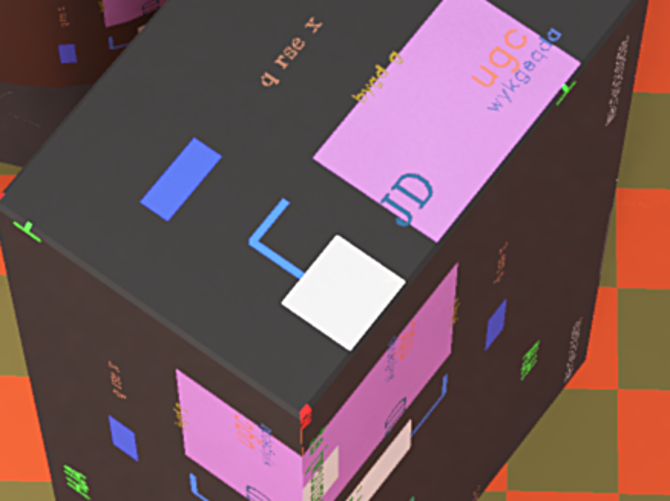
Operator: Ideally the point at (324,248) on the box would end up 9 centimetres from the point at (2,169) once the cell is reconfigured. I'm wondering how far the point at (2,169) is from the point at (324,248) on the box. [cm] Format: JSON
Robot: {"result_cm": 20}
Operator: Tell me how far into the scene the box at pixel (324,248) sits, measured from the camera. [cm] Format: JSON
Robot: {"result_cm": 55}
